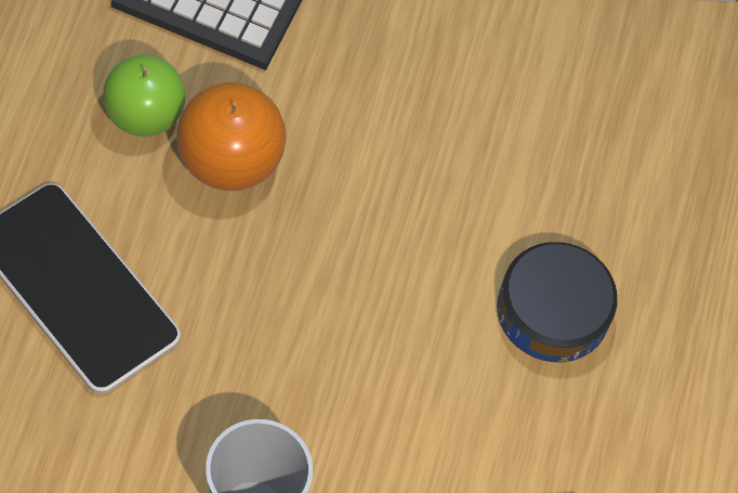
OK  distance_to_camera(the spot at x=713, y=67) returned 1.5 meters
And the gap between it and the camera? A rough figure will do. 1.5 meters
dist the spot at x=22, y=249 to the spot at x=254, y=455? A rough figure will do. 0.2 meters
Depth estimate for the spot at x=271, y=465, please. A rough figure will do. 1.3 meters
